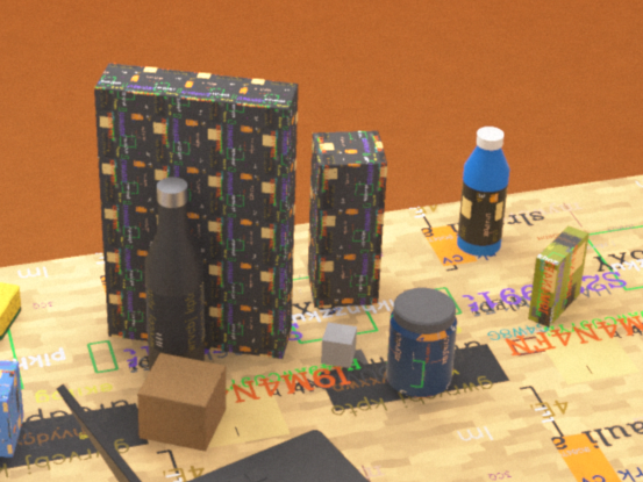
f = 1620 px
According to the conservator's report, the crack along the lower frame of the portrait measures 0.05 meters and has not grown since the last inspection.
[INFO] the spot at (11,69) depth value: 3.94 meters
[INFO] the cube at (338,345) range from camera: 1.73 meters
